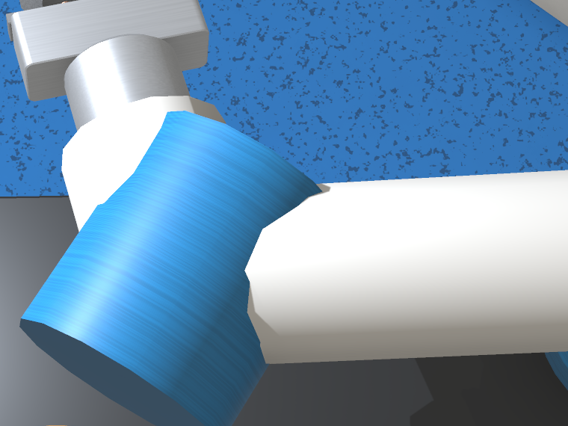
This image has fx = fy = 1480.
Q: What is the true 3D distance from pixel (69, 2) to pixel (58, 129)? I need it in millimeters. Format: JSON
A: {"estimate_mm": 1060}
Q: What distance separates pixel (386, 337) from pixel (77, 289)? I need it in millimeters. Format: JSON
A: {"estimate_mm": 126}
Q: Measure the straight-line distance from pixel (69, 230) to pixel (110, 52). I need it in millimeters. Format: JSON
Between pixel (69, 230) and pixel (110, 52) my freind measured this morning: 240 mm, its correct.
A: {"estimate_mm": 240}
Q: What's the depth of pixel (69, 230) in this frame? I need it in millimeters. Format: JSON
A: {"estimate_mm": 866}
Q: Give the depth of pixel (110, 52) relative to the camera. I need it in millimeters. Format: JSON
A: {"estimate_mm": 646}
